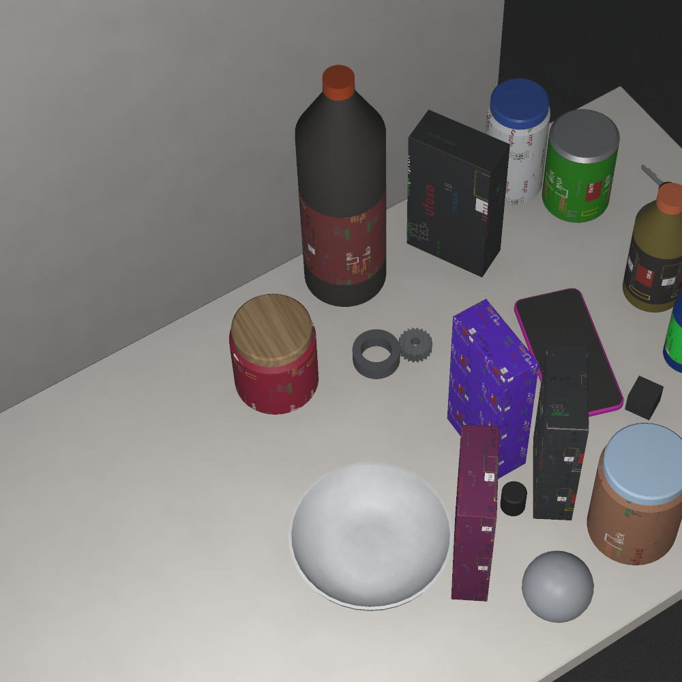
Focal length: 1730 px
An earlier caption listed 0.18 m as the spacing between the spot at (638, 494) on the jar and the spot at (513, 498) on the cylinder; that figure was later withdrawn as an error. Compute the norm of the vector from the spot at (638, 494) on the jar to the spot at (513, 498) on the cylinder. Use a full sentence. The 3D distance between the spot at (638, 494) on the jar and the spot at (513, 498) on the cylinder comes to 0.16 m.
